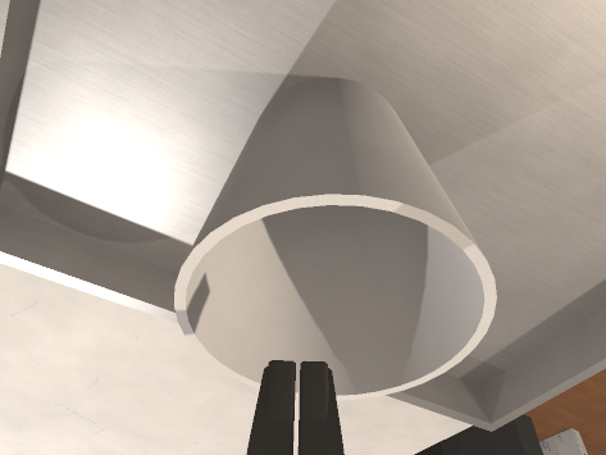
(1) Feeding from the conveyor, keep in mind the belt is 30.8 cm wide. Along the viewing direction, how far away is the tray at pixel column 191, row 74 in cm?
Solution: 17.6 cm
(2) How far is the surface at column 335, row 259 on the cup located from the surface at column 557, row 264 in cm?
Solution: 11.7 cm
